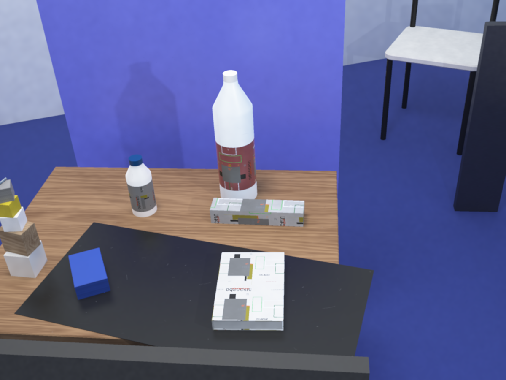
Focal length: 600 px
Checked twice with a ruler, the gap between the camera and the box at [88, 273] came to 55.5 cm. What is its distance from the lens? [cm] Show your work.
Depth = 55.5 cm (given)
Answer: 55.5 cm
